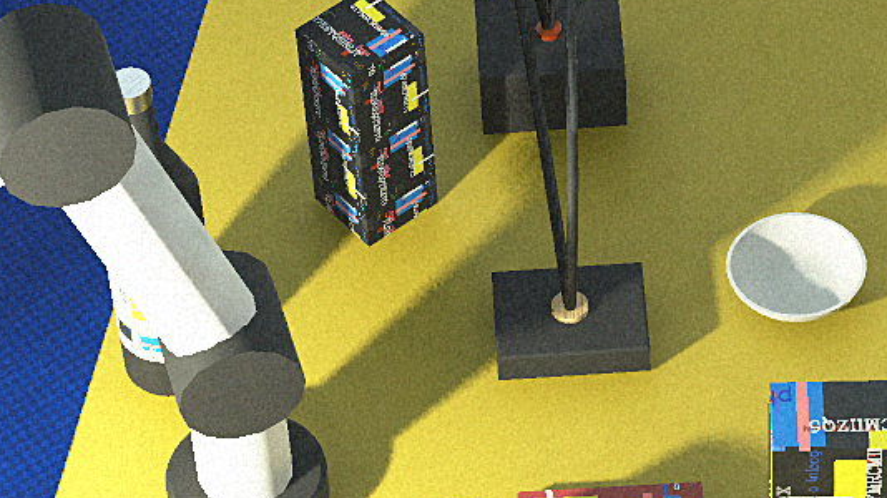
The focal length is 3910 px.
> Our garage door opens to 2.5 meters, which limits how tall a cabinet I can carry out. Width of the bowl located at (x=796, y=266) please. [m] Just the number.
0.11
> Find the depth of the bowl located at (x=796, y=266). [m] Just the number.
2.99
